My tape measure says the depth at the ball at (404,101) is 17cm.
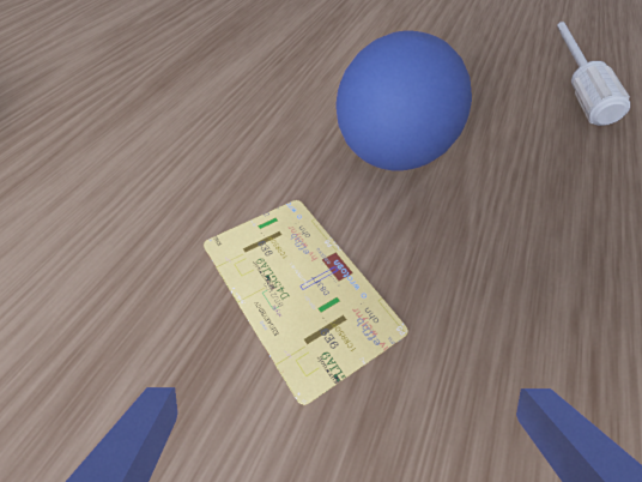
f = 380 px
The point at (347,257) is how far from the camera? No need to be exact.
18cm.
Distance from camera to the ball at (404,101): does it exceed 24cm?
No.
